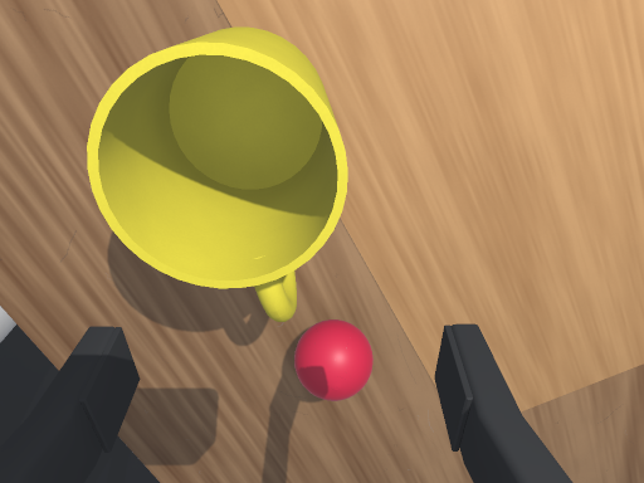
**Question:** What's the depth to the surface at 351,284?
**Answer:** 25.6 cm.

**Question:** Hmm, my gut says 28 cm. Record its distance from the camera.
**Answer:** 25.6 cm.

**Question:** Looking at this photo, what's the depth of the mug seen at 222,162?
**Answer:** 21.6 cm.

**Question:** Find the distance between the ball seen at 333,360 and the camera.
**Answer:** 23.1 cm.

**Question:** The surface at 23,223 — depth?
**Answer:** 23 cm.

